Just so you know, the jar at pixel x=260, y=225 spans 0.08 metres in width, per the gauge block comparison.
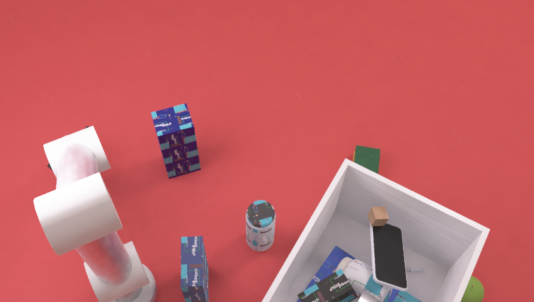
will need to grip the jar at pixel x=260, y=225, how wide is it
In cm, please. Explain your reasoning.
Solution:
True size ~ 8.0 cm (your figure)
So the width is 8.0 cm.
